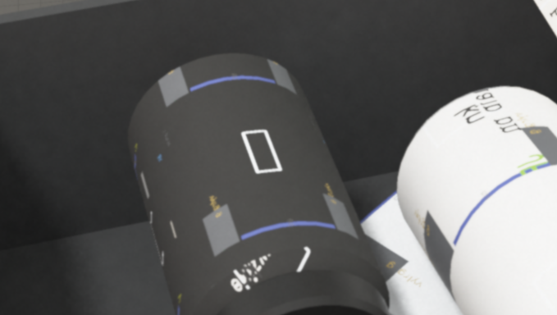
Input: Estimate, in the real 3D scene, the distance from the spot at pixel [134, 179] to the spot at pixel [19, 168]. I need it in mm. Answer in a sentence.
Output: The Euclidean distance from the spot at pixel [134, 179] to the spot at pixel [19, 168] measures 49 mm.
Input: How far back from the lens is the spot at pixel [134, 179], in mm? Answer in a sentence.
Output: Seen from the camera, the spot at pixel [134, 179] lies at a depth of 623 mm.
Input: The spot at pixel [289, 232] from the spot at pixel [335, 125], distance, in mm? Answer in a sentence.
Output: In the real scene, the spot at pixel [289, 232] and the spot at pixel [335, 125] are separated by 172 mm, point to point.
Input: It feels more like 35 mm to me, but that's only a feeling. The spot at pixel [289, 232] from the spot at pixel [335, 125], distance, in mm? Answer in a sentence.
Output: A straight line from the spot at pixel [289, 232] to the spot at pixel [335, 125] would be 172 mm long.
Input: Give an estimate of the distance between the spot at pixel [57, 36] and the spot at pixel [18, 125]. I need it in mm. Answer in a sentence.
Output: The distance from the spot at pixel [57, 36] to the spot at pixel [18, 125] is 44 mm.
